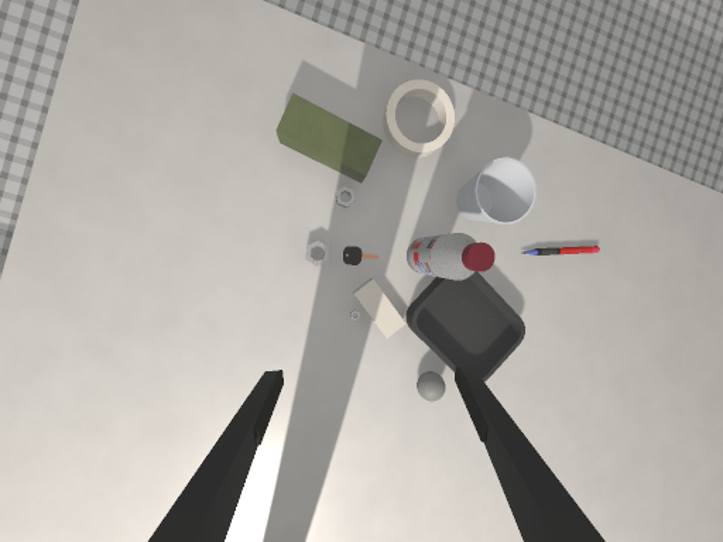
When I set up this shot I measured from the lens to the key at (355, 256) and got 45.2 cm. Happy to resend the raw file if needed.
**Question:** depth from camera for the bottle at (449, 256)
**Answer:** 33.6 cm

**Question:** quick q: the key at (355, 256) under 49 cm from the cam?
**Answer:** yes

